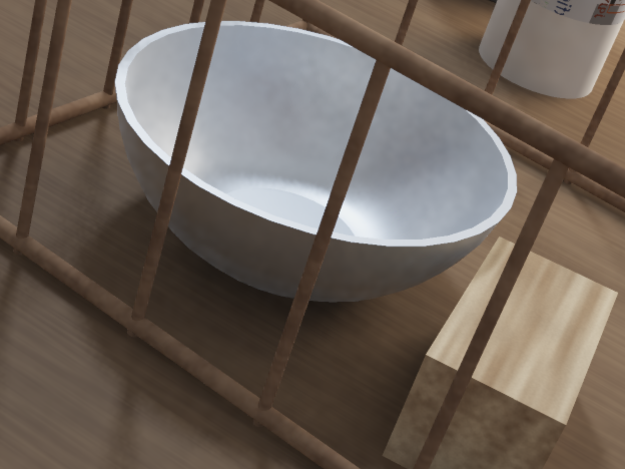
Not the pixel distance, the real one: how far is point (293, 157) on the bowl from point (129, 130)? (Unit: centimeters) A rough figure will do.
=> They're about 10 centimeters apart.
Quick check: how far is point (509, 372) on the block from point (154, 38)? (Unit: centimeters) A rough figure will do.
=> roughly 17 centimeters
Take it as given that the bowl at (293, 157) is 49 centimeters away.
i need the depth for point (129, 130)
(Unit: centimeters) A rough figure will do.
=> 39 centimeters.
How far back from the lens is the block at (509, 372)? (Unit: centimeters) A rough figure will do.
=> It's 36 centimeters away.
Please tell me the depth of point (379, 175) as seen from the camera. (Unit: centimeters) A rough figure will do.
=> 49 centimeters from the camera.
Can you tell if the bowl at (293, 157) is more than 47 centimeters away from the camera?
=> Yes.
